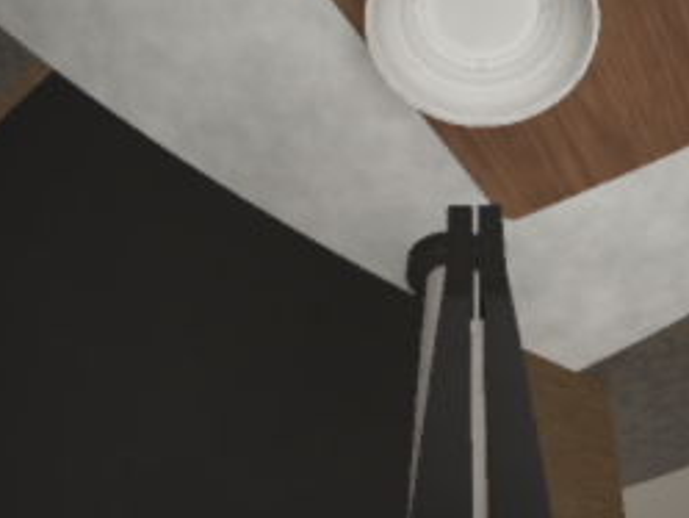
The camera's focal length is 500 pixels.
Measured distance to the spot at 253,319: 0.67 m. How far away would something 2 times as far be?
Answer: 1.34 m
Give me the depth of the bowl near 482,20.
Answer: approx. 0.266 m
